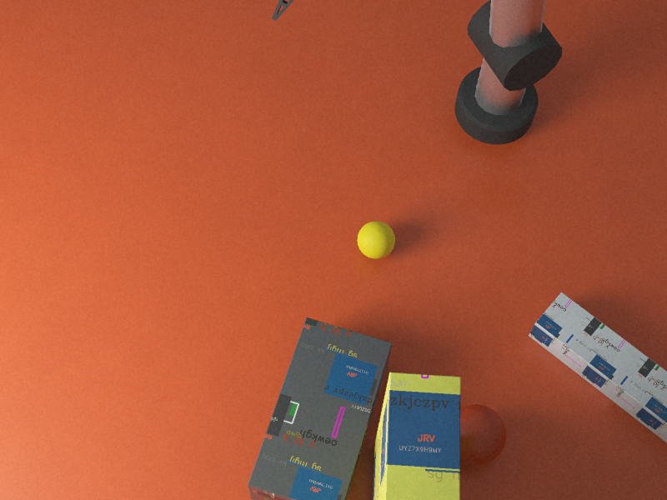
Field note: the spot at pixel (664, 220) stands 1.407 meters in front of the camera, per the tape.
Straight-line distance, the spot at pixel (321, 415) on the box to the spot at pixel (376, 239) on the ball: 0.259 meters.
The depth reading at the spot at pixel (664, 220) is 1.407 meters.
